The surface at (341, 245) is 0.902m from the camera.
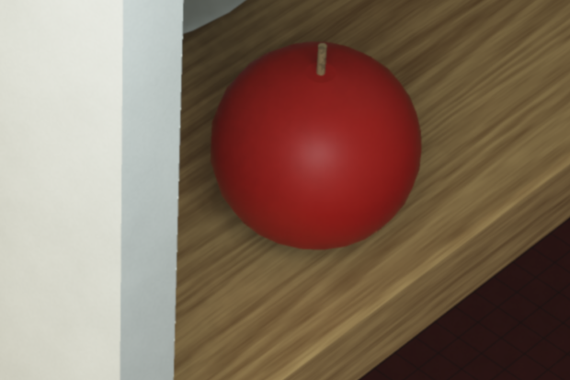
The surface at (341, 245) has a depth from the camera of 0.902m.
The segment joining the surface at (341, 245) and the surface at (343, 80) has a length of 0.051m.
